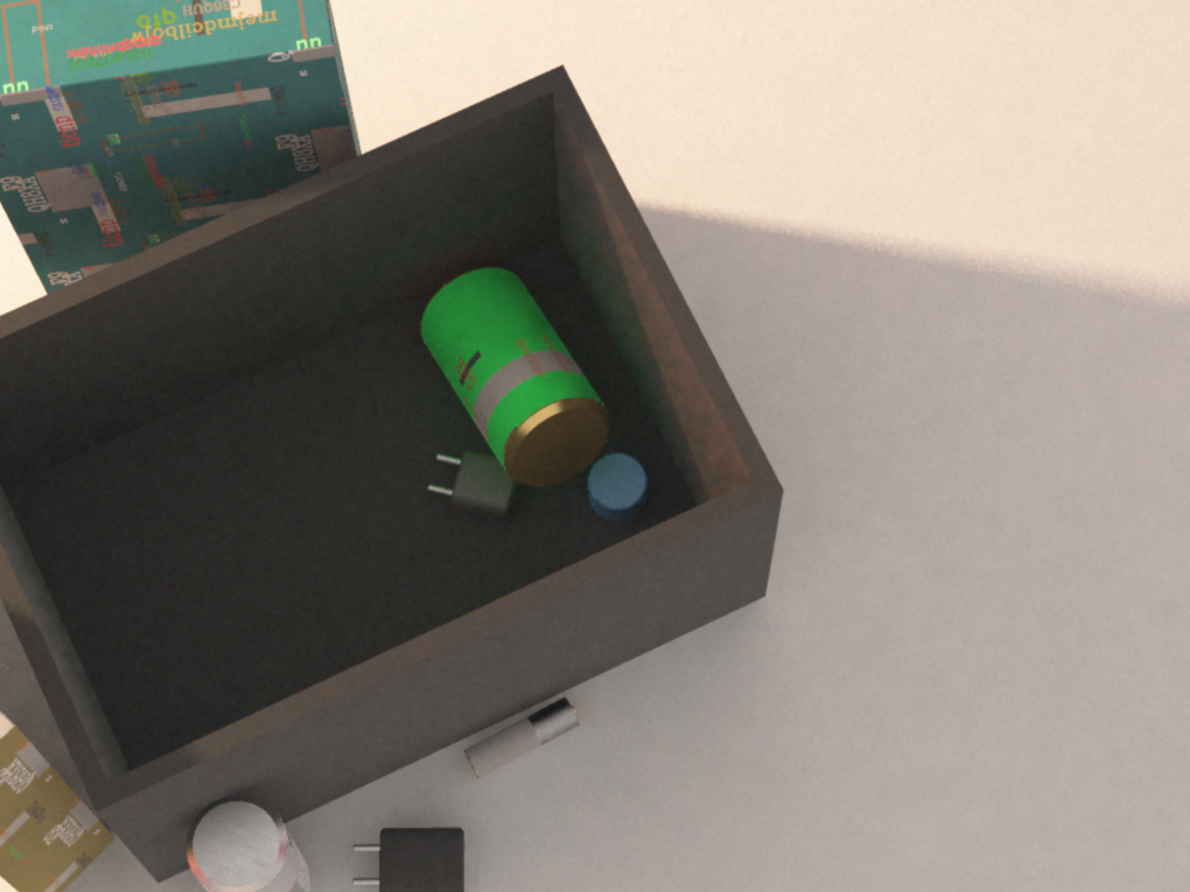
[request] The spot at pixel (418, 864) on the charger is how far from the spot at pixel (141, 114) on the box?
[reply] 0.44 metres
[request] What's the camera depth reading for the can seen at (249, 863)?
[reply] 1.67 metres
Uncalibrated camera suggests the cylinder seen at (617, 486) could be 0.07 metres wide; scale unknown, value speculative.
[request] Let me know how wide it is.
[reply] 0.03 metres
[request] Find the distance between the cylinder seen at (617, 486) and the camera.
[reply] 1.84 metres
